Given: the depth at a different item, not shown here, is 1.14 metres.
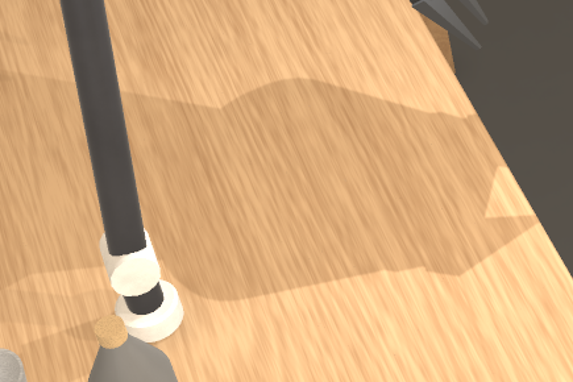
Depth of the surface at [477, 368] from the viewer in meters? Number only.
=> 2.23
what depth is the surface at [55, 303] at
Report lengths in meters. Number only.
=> 2.44
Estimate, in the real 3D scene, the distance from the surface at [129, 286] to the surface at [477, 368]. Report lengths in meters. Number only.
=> 0.4
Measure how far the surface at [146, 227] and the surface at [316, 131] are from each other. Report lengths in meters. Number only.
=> 0.25
